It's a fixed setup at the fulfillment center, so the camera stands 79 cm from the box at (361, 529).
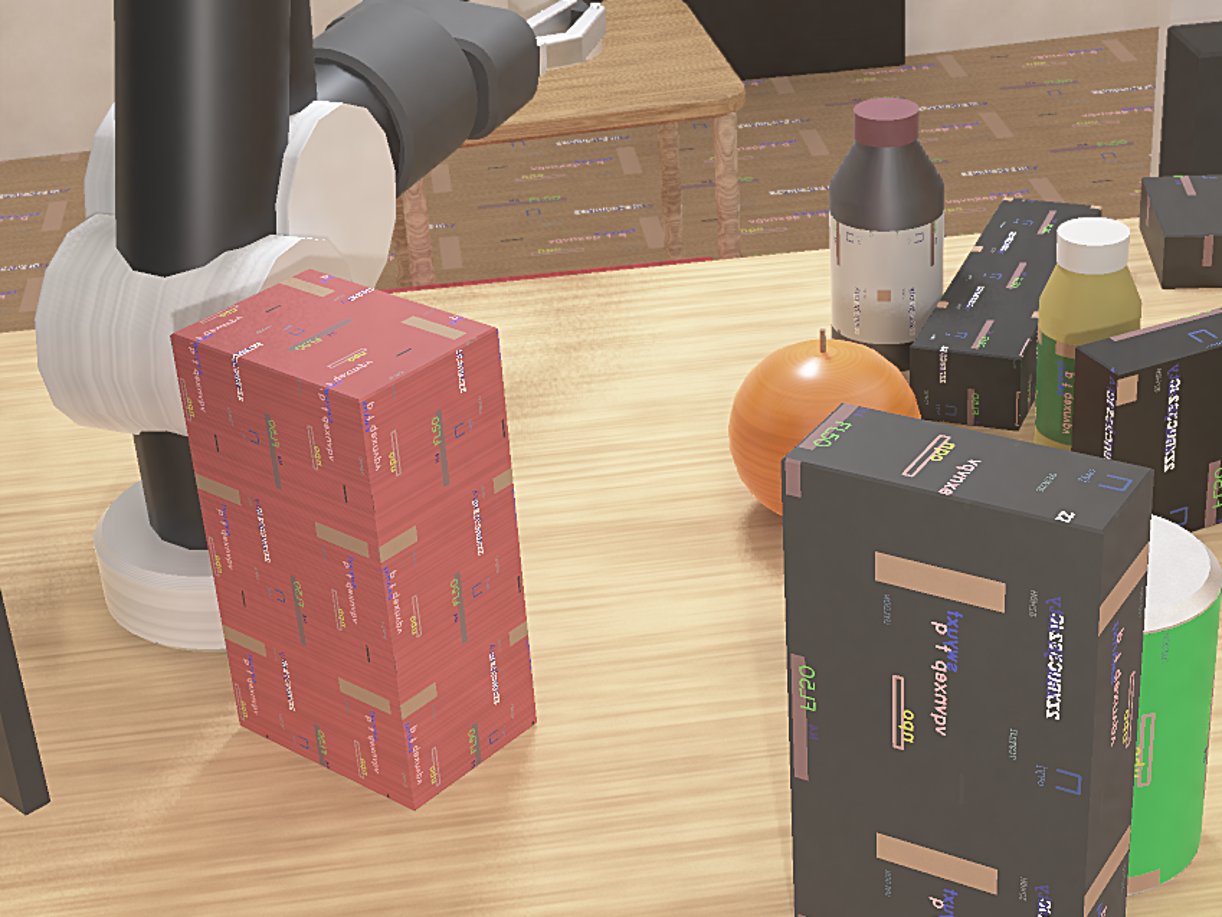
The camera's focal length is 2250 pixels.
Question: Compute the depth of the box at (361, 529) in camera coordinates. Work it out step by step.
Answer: Distance = 79.0 cm (given)
There's nothing to calculate: the depth is 79.0 cm.
